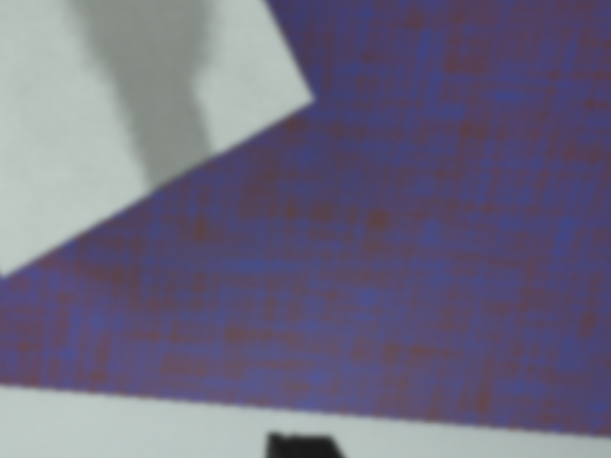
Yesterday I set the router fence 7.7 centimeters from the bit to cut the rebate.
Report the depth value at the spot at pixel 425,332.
18.9 centimeters
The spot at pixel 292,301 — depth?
18 centimeters
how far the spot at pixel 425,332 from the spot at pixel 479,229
2.6 centimeters
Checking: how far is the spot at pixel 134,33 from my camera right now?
12.3 centimeters
